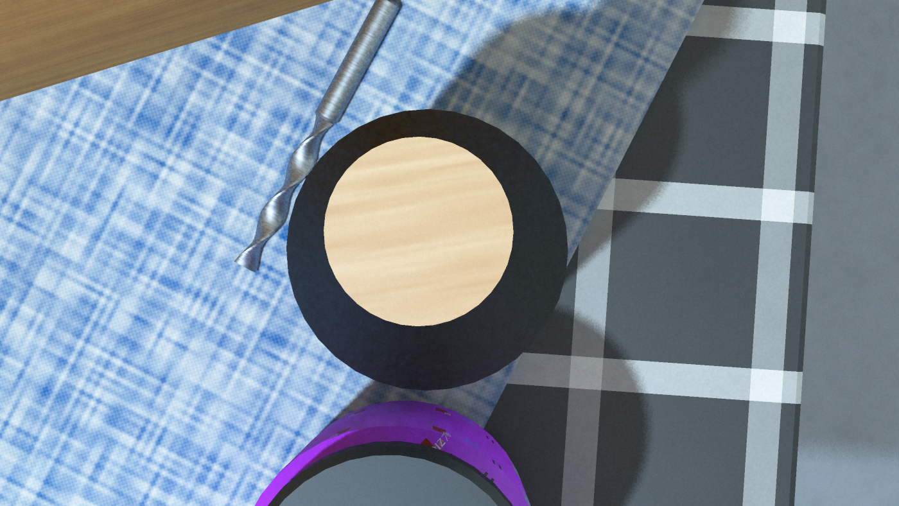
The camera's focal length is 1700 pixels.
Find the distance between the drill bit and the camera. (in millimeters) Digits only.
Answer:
494
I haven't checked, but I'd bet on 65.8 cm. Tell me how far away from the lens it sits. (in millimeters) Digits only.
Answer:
494
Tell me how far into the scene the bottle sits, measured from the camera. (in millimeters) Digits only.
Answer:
268
